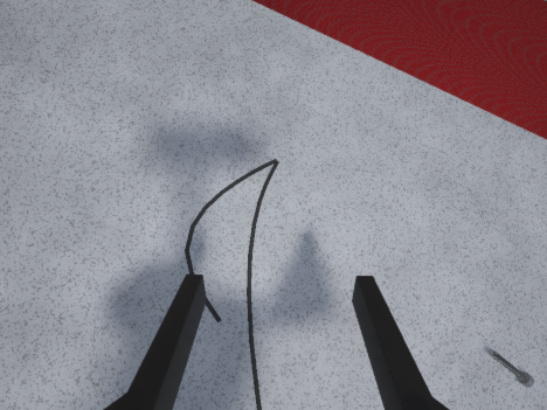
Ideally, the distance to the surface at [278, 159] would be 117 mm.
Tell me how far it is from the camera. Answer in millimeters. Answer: Its depth is about 228 mm.
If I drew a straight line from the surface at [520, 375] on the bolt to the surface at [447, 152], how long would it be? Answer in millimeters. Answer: Close to 183 mm.
